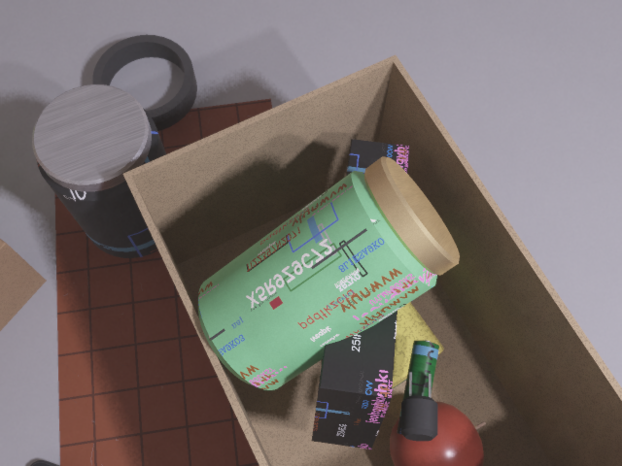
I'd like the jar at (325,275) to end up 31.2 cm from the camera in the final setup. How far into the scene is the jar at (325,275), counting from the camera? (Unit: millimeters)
376 mm or so.
